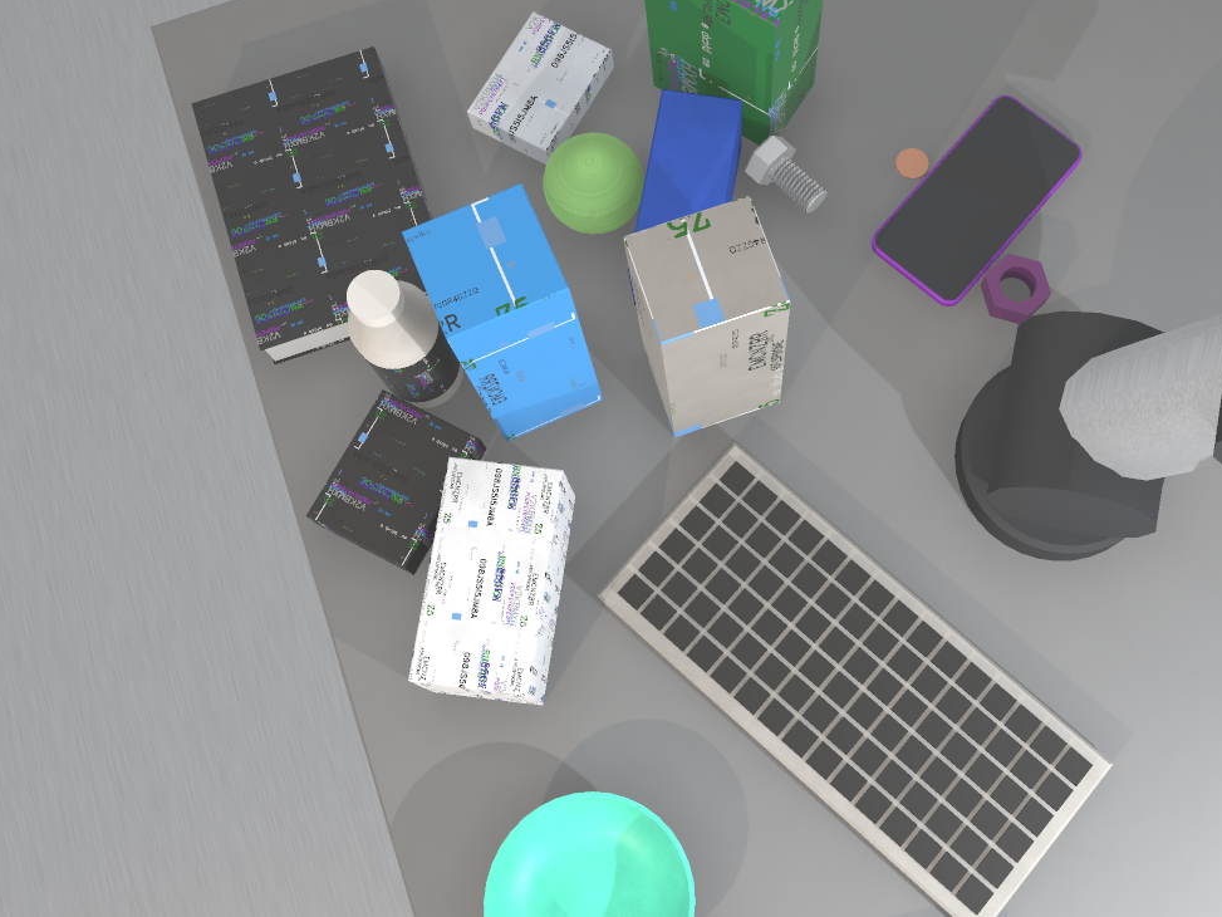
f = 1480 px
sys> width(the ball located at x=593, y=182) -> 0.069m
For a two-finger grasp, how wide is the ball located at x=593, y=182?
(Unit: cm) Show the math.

True size = 6.9 cm (from the question)
No estimate is needed, so the answer is 6.9 cm.
